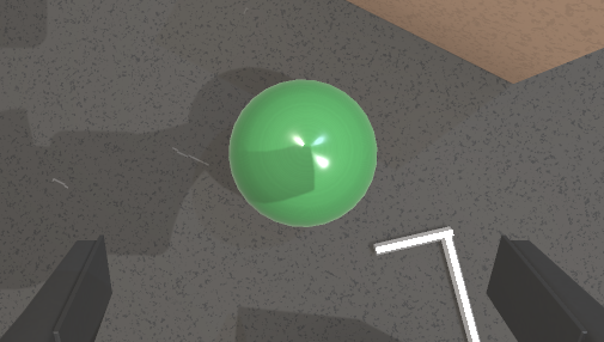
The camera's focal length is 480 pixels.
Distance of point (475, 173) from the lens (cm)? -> 20 centimeters
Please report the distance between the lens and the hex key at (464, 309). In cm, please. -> 19.4 centimeters
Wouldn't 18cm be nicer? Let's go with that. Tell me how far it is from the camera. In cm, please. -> 19.4 centimeters
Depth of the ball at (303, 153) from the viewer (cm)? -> 14.4 centimeters
